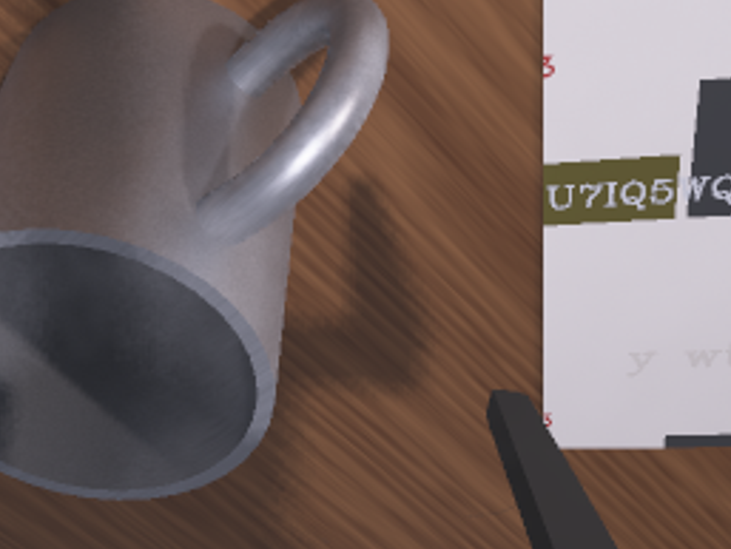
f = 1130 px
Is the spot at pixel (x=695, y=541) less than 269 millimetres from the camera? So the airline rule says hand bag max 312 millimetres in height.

No.

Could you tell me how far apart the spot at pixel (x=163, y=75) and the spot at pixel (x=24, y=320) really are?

Looks like 65 millimetres.

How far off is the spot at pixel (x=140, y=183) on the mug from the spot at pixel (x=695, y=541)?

Looks like 232 millimetres.

